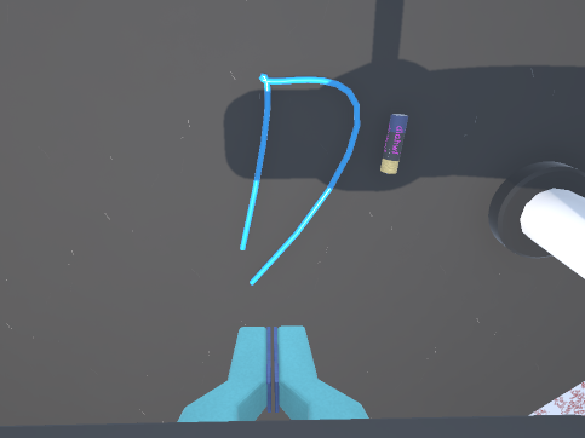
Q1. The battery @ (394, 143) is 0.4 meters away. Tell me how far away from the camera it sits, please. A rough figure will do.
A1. Using the given value, 0.4 meters.

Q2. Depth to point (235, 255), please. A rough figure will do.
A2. 0.46 meters from the camera.

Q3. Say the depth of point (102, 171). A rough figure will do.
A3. 0.41 meters.

